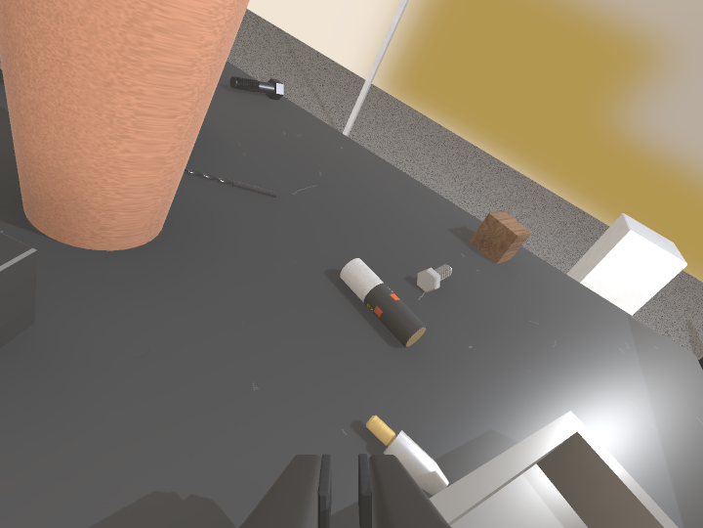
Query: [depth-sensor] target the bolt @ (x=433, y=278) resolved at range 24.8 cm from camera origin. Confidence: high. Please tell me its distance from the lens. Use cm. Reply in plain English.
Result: The bolt @ (x=433, y=278) has a depth from the camera of 24.8 cm.
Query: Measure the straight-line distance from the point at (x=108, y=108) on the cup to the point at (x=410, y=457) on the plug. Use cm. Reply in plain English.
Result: In the real scene, the point at (x=108, y=108) on the cup and the point at (x=410, y=457) on the plug are separated by 15 cm, point to point.
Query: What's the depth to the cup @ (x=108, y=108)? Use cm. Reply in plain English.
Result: The camera sees the cup @ (x=108, y=108) at a depth of 13.4 cm.
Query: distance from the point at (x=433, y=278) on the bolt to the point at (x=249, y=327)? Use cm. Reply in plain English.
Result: Measured point to point, the point at (x=433, y=278) on the bolt and the point at (x=249, y=327) are 11.5 cm apart.
